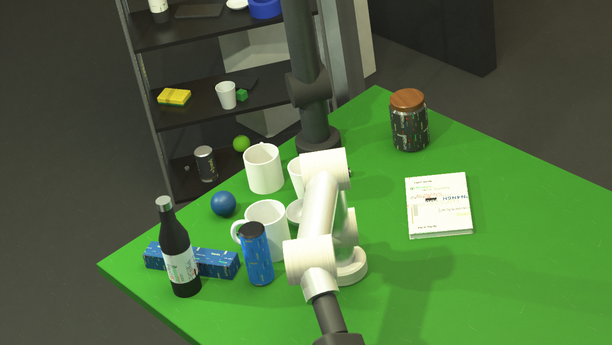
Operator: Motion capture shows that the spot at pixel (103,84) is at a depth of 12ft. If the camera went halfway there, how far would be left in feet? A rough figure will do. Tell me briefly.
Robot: Going by the figure you gave, it's 6ft.
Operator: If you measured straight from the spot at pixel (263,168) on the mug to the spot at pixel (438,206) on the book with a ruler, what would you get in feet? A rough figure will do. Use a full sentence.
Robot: The straight-line distance between the spot at pixel (263,168) on the mug and the spot at pixel (438,206) on the book is 1ft.
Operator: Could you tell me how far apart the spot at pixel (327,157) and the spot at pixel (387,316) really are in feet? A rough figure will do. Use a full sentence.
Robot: Taking depth into account, the spot at pixel (327,157) and the spot at pixel (387,316) are 1ft apart.
